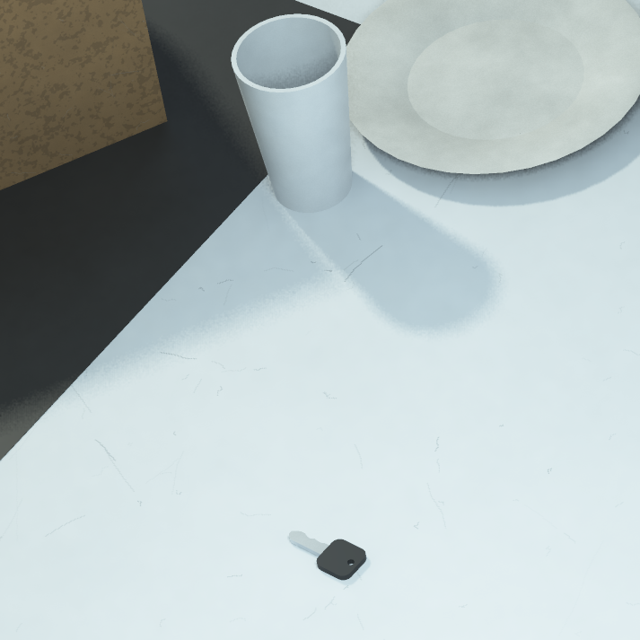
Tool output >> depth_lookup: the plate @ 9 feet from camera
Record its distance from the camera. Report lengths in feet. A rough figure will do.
9 feet.
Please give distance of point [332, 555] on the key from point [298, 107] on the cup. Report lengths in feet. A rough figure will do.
1 foot
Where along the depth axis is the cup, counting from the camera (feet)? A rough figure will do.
It's 9 feet away.
